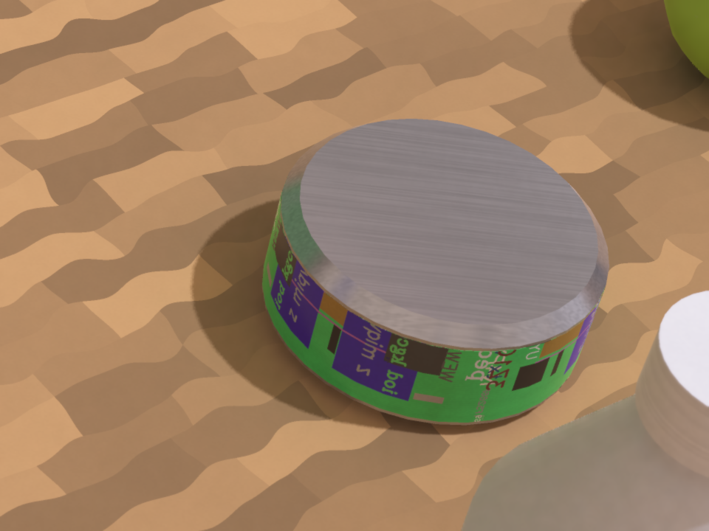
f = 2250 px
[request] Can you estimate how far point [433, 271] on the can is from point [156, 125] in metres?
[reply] ~0.113 meters
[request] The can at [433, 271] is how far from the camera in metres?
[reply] ~0.549 meters
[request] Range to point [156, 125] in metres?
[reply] ~0.624 meters
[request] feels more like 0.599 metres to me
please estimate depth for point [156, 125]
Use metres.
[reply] ~0.624 meters
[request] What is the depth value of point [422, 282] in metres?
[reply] ~0.545 meters
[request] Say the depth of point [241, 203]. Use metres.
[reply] ~0.607 meters
